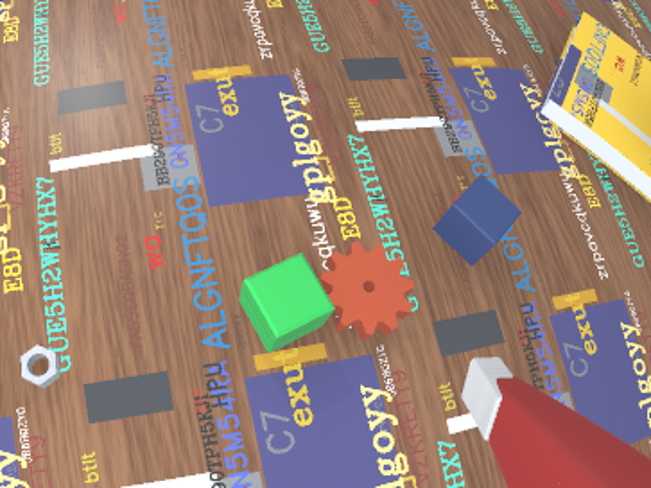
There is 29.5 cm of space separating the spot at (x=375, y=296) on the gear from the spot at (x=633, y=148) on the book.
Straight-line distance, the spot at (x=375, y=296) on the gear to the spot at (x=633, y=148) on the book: 29.5 cm.
